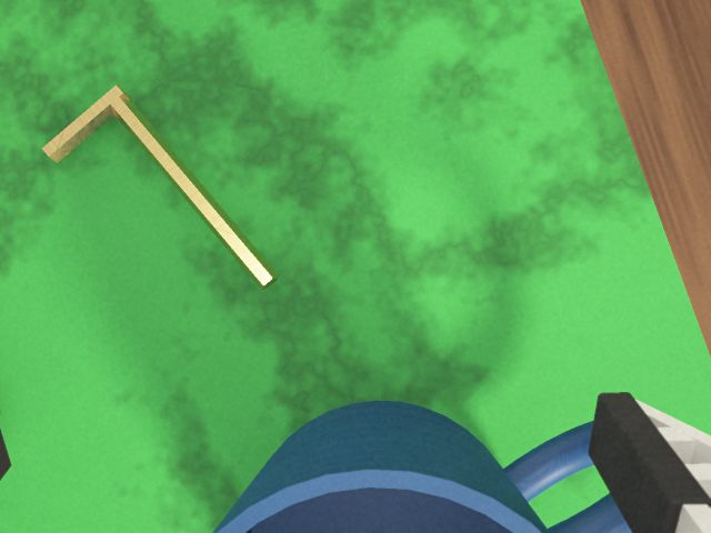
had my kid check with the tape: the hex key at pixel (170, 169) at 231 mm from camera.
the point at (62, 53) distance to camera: 245 mm.
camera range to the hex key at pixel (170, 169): 231 mm.
